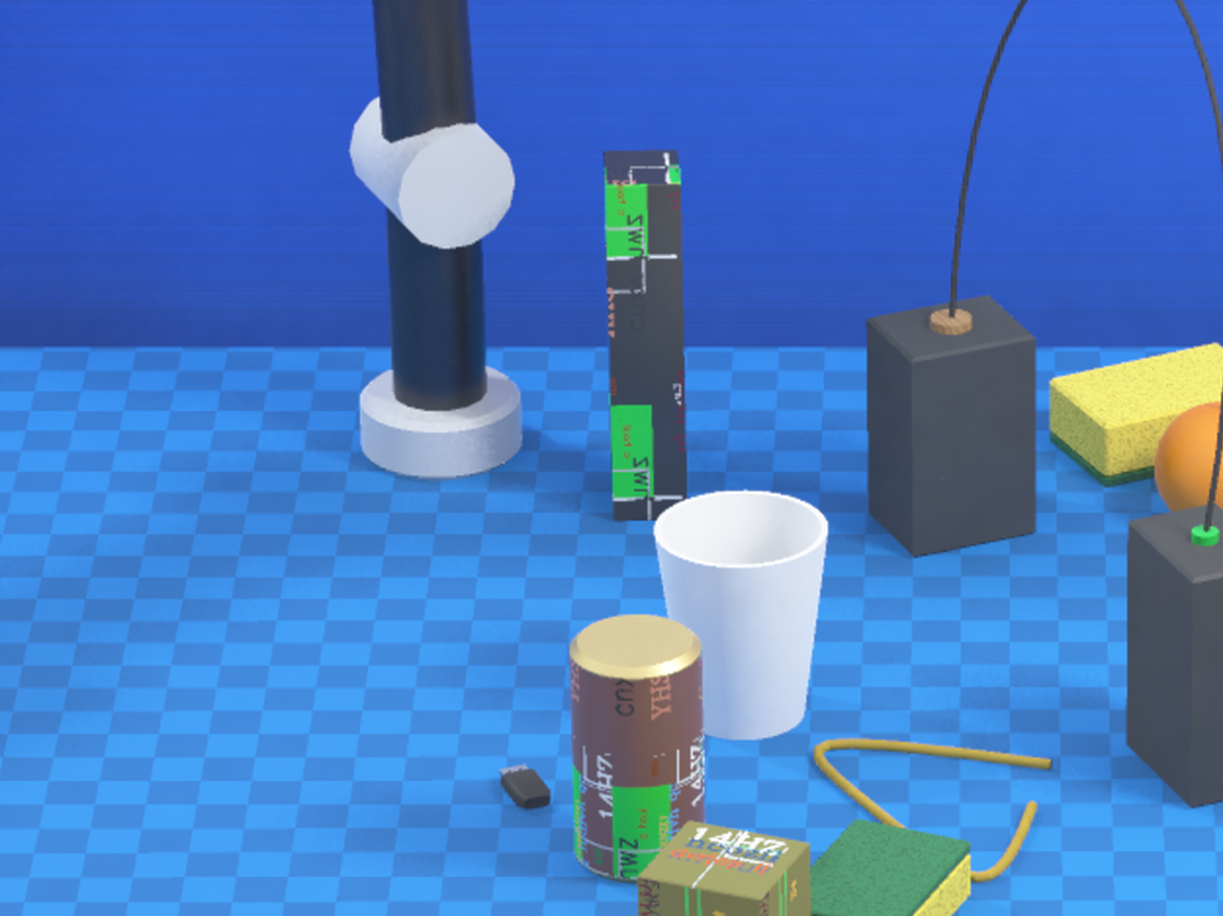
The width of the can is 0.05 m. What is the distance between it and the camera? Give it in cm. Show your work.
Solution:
True size ~ 5.0 cm (as stated)
Opposite edges: (571, 749), (702, 746)
Apparent size = sqrt((702 - 571)**2 + (749 - 746)**2) = 131 px
Focal length ~ 8750 px
Depth = focal length * true size / apparent size = 8750 * 5.0 / 131 = 334.0 cm
